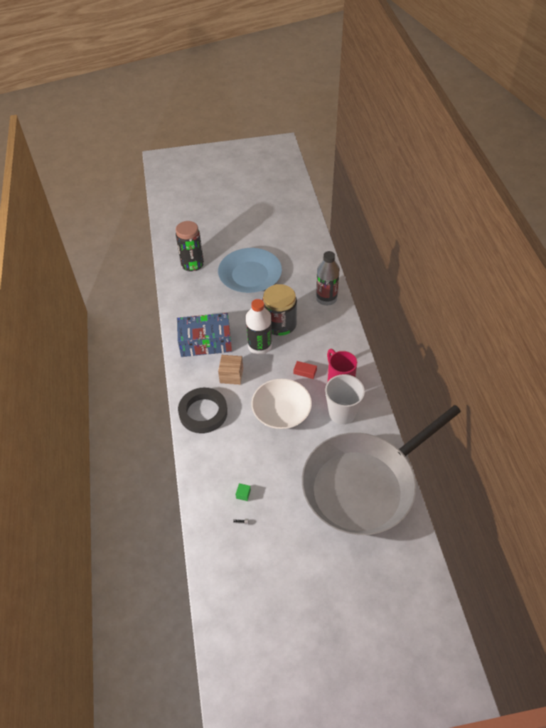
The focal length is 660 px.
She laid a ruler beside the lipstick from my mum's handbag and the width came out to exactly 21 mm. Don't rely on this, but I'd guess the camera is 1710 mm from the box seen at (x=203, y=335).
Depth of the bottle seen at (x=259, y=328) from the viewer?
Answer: 1584 mm
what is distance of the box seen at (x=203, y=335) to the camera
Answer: 1624 mm
